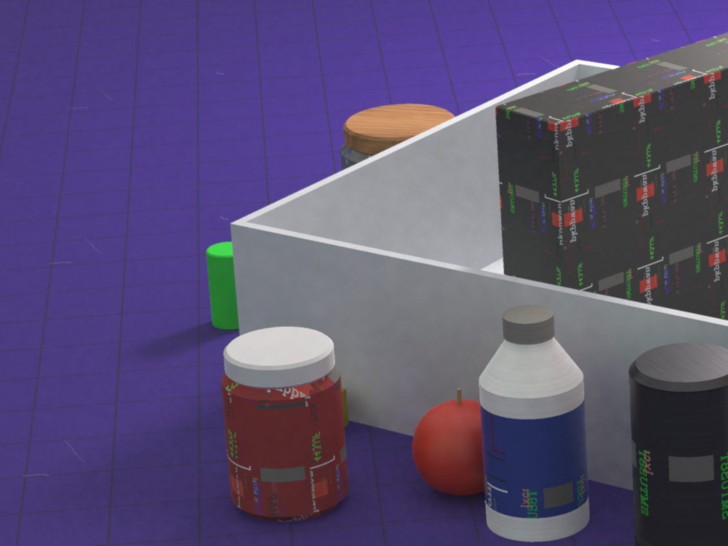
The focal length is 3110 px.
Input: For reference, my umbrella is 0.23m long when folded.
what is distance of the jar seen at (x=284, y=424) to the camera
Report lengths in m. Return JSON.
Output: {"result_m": 1.83}
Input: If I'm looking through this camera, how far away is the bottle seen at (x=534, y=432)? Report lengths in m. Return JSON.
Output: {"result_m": 1.79}
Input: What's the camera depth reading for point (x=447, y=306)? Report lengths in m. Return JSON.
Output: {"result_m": 1.91}
